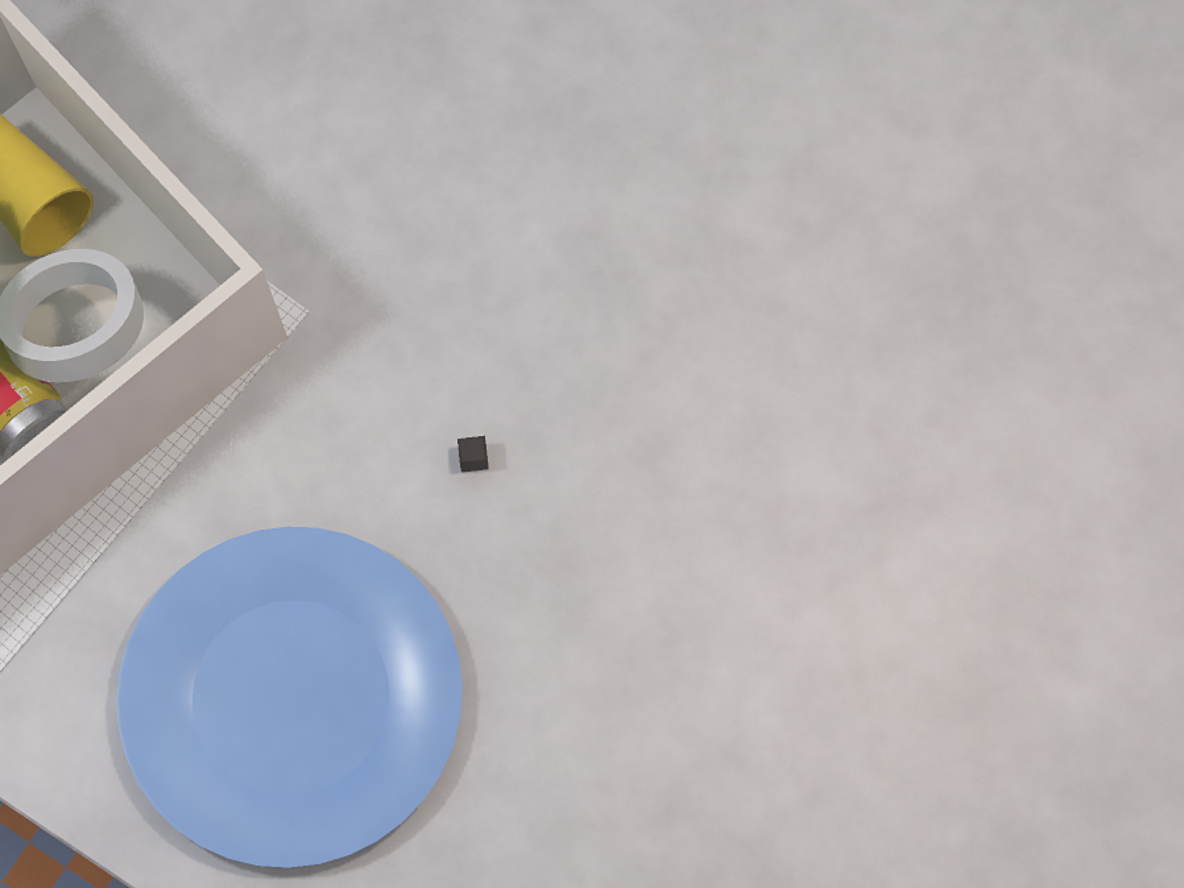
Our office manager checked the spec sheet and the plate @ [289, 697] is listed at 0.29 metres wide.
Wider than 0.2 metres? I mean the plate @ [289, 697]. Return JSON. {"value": true}
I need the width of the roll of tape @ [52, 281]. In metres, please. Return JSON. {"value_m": 0.12}
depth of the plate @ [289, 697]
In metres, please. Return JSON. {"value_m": 1.77}
